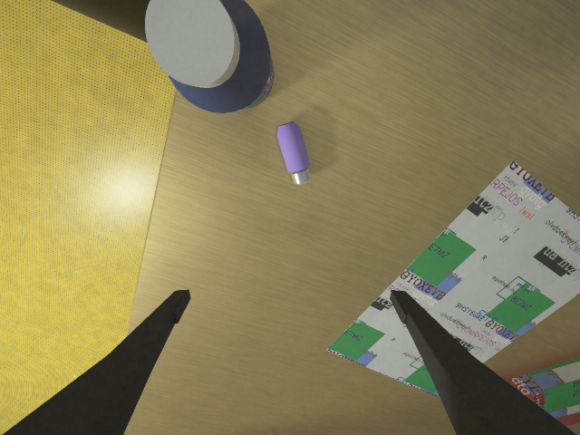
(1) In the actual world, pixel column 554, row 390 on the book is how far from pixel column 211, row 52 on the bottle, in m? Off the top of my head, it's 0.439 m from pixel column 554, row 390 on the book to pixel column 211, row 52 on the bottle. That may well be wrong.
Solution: 0.557 m
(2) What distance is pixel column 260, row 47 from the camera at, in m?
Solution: 0.113 m
